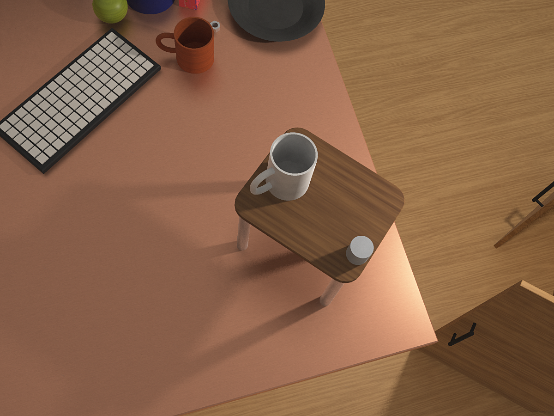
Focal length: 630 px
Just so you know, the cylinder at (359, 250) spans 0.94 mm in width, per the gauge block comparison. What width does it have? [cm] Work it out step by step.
0.94 mm can't be right, so I'll go by the picture.
Distance from the camera: about 89.8 cm
Edge pixels: (350, 244), (369, 256)
Size in the image = sqrt((369 - 350)^2 + (256 - 244)^2) = 22 px
Real size = distance from the camera * size in the image / focal length = 89.8 * 22 / 630 = 3.1 cm
